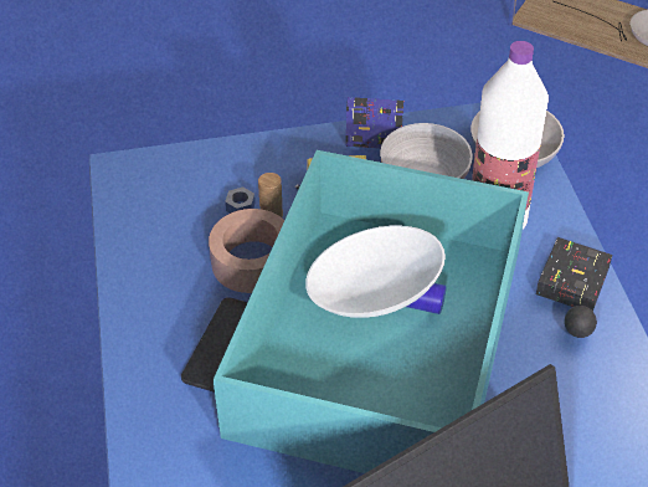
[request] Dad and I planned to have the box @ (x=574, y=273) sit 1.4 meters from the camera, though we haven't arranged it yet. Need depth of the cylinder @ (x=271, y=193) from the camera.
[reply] Seen from the camera, the cylinder @ (x=271, y=193) lies at a depth of 1.55 meters.
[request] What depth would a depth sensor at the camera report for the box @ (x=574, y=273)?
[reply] The z-distance from the camera to the box @ (x=574, y=273) is 1.51 meters.
